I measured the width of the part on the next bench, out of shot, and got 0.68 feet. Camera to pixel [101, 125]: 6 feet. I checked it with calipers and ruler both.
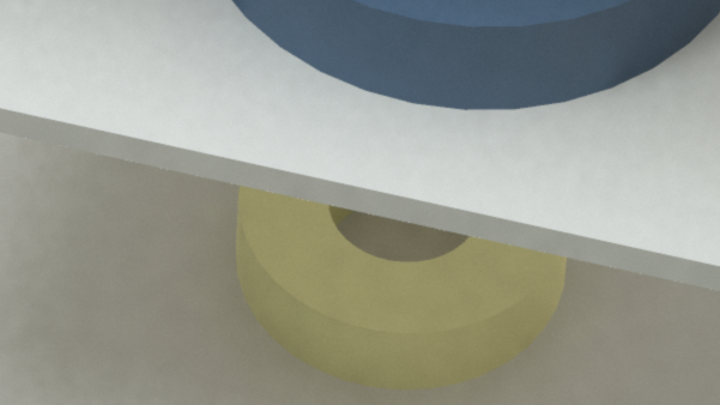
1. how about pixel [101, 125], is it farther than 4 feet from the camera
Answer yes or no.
Yes
